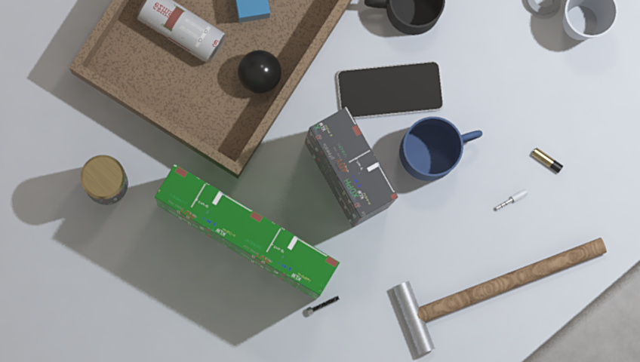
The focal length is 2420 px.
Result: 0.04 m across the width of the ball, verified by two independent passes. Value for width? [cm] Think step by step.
True size ≈ 4.0 cm (your figure)
There's nothing to calculate: the width is 4.0 cm.
